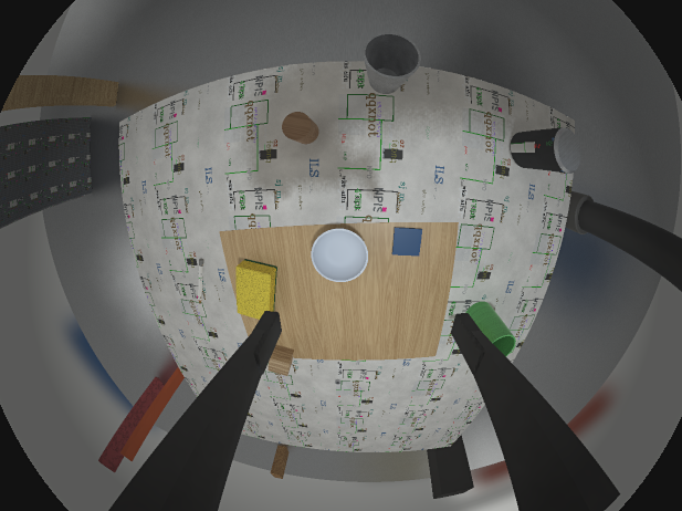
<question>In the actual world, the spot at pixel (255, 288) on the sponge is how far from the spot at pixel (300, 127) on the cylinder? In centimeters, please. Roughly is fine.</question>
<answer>27</answer>
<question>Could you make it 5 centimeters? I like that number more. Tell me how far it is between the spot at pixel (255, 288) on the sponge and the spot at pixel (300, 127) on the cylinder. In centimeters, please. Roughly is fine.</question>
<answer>27</answer>
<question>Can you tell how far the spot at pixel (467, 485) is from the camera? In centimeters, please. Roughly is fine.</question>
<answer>109</answer>
